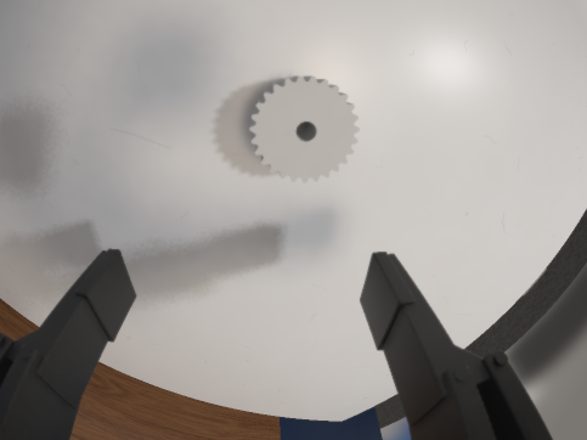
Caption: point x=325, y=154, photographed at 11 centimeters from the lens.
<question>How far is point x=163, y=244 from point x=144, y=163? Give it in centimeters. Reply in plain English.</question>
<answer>Going straight from point x=163, y=244 to point x=144, y=163 covers 5.3 centimeters.</answer>
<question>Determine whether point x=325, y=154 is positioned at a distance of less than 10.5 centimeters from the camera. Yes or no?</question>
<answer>no</answer>
